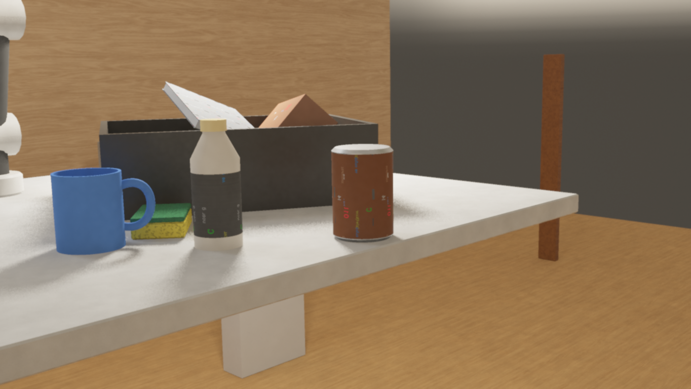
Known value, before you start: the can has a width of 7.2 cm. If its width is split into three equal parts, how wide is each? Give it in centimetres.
2.4cm
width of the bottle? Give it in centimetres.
5.6cm
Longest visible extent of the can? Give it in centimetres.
11.5cm
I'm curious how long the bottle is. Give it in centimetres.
15.1cm
